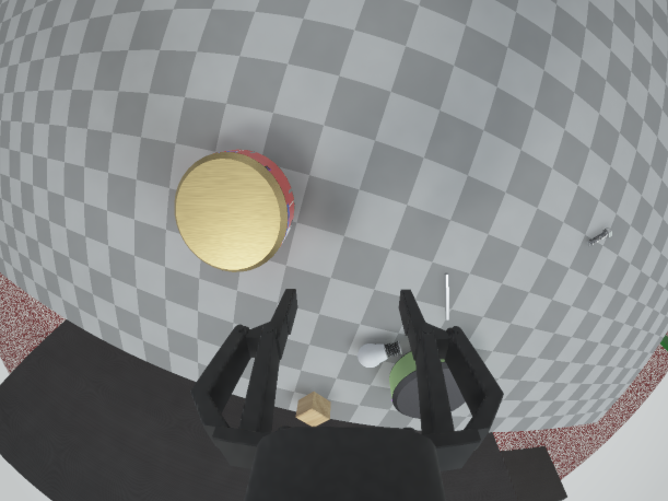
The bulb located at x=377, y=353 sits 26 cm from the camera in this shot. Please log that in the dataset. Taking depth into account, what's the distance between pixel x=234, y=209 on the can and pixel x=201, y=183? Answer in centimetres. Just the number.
3.1
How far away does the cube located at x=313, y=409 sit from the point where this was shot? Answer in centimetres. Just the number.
28.6
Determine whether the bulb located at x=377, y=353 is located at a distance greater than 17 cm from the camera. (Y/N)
Y
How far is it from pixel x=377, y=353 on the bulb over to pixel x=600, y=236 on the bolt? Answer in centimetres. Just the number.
27
